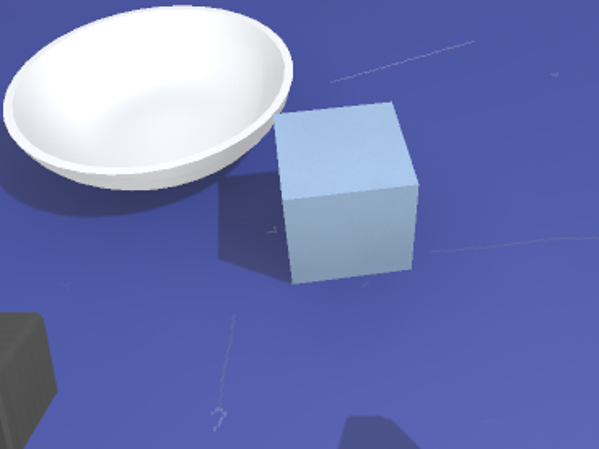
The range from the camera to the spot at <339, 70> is 27 centimeters.
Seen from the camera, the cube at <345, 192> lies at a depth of 17 centimeters.
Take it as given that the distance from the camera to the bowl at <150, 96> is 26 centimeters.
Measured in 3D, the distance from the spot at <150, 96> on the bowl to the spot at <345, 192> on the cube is 12 centimeters.
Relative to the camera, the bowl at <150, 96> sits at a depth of 26 centimeters.
